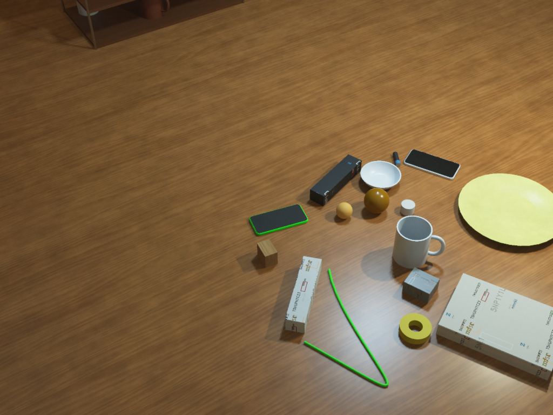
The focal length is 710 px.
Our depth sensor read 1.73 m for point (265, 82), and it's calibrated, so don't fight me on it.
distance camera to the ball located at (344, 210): 1.37 m
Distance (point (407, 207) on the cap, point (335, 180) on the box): 0.15 m
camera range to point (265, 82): 1.73 m
